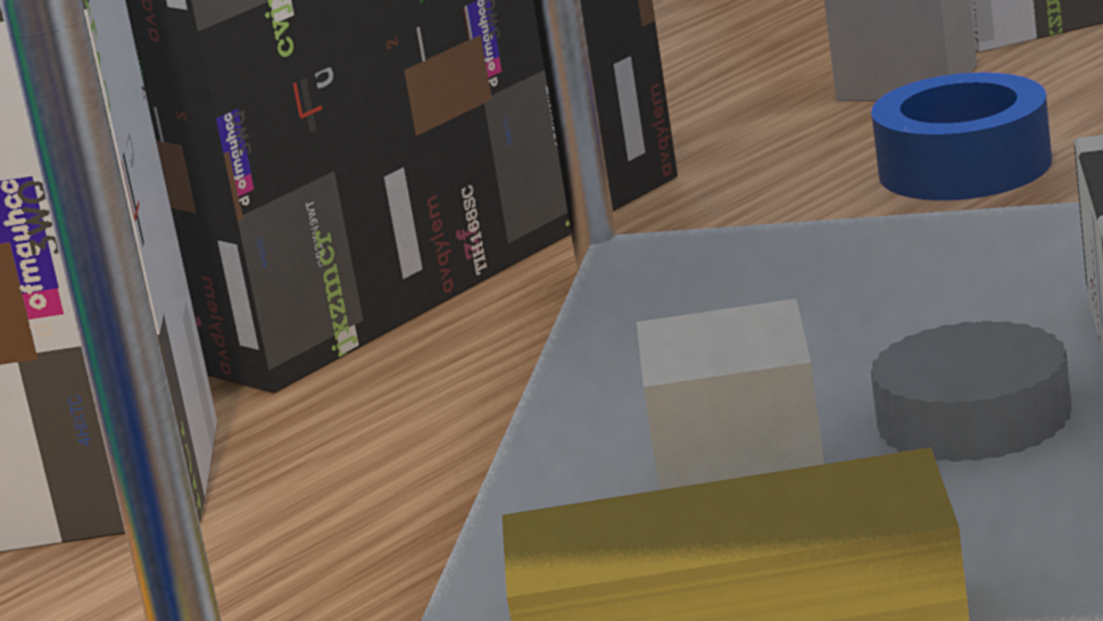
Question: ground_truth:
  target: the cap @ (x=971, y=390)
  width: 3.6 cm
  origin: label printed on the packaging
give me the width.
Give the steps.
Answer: Physical size = 3.6 cm (from the question)
So the width is 3.6 cm.
